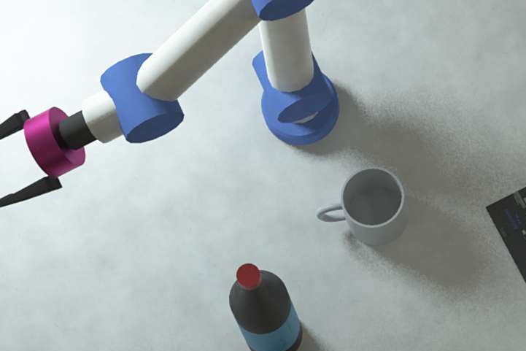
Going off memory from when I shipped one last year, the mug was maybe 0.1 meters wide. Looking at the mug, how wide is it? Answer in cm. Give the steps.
Depth: about 441.8 cm
Endpoints: (342, 189), (407, 223)
Size in the image = sqrt((407 - 342)^2 + (223 - 189)^2) = 73 px
Focal length: about 3330 px
Real size = depth * size in the image / focal length = 441.8 * 73 / 3330 = 9.7 cm
